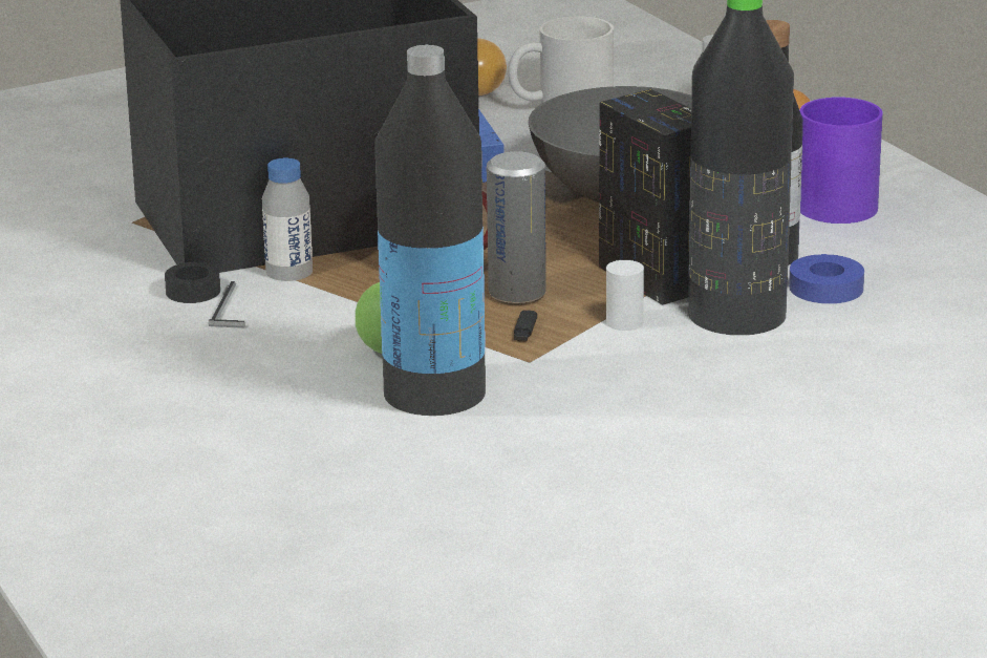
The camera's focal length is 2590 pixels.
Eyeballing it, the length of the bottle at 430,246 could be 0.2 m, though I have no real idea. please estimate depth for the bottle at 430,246 2.1 m
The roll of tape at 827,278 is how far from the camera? 2.4 m
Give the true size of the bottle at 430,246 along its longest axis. 0.3 m
